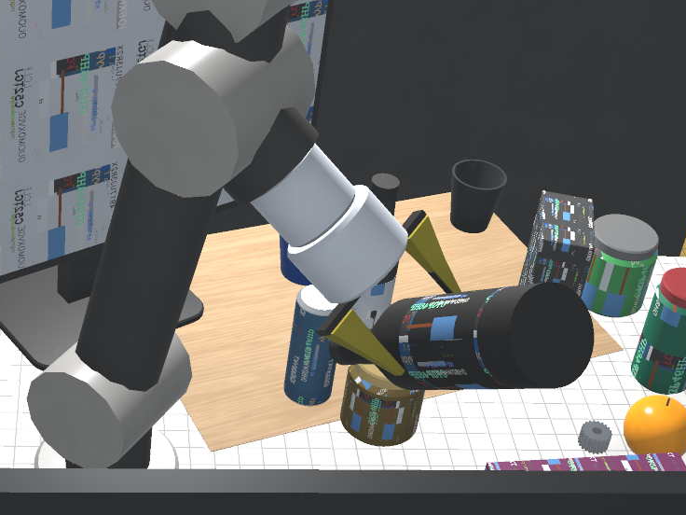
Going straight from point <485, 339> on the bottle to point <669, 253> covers 1360 millimetres.
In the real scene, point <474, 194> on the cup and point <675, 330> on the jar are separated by 348 millimetres, point to point.
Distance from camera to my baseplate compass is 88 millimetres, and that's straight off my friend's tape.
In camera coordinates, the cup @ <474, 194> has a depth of 1854 millimetres.
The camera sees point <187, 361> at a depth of 1388 millimetres.
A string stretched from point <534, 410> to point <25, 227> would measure 596 millimetres.
